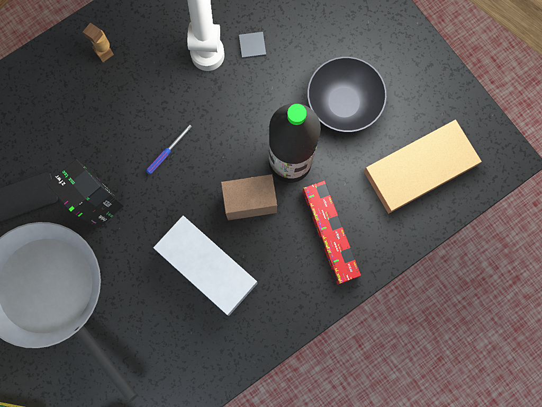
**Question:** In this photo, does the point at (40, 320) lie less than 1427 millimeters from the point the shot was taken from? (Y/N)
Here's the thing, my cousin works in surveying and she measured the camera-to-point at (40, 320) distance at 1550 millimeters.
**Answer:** N.

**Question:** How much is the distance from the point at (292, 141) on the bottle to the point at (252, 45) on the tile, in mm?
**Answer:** 466

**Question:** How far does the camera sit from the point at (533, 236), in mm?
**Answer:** 2463

